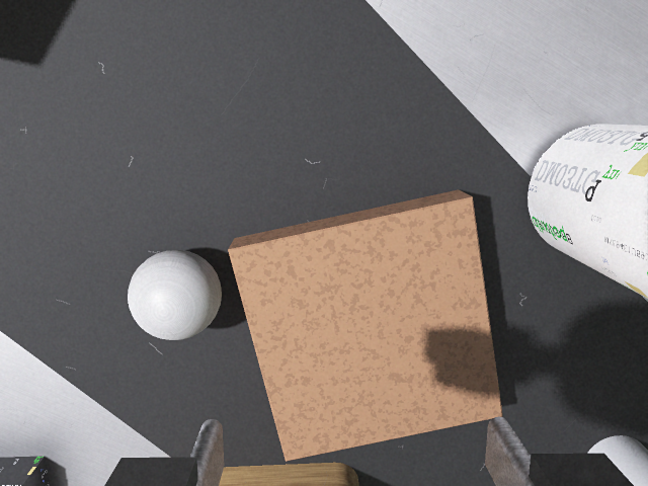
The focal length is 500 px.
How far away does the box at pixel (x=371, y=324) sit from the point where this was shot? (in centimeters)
24.4 centimeters, roughly.
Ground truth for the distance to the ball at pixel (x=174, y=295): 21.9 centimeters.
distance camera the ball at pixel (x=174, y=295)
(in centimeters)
No need to estimate: it's 21.9 centimeters.
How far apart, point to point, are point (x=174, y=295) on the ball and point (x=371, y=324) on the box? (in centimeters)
Straight line: 9.3 centimeters.
